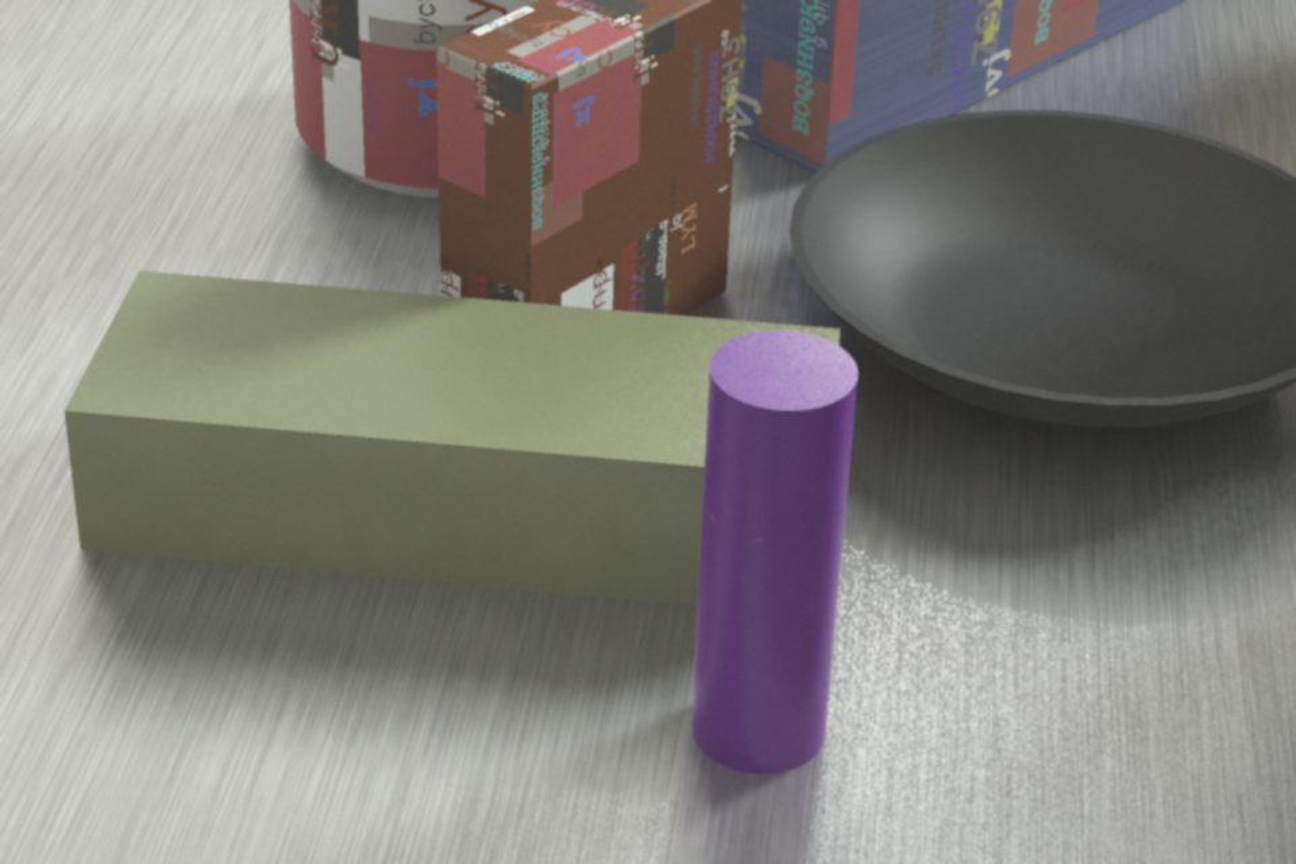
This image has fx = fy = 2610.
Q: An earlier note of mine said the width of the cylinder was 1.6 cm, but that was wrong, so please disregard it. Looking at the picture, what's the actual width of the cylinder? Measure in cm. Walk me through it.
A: Depth ≈ 48.5 cm
Edges: (701, 546), (840, 558)
Size in pixels = √((840 - 701)² + (558 - 546)²) = 140 px
Physical size = depth · size in pixels / focal length = 48.5 · 140 / 2610 = 2.6 cm
